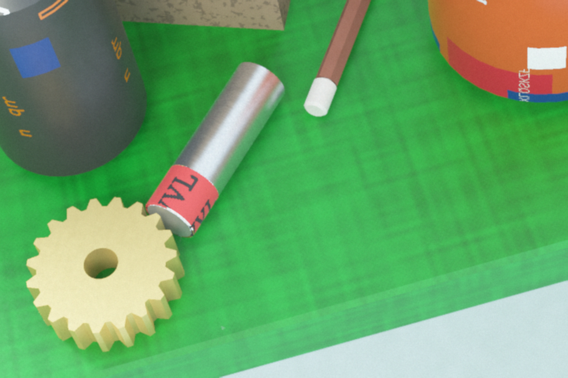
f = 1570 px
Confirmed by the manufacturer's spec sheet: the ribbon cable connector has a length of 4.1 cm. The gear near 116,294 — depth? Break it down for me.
Actual size ≈ 5.6 cm
Endpoints: (34, 303), (176, 246)
Size in pixels = √((176 − 34)² + (303 − 246)²) = 153 px
Depth = focal length × actual size ÷ size in pixels = 1570 × 5.6 ÷ 153 = 57.5 cm
